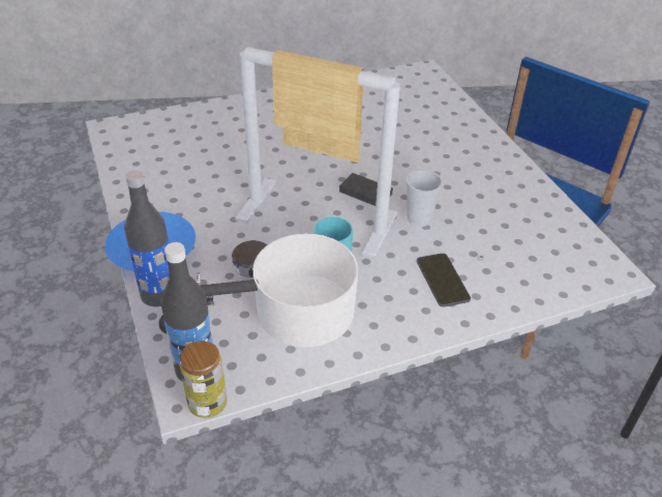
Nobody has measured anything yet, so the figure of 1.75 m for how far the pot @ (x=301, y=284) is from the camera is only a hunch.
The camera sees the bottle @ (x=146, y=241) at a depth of 1.32 m.
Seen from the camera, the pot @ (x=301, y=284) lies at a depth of 1.49 m.
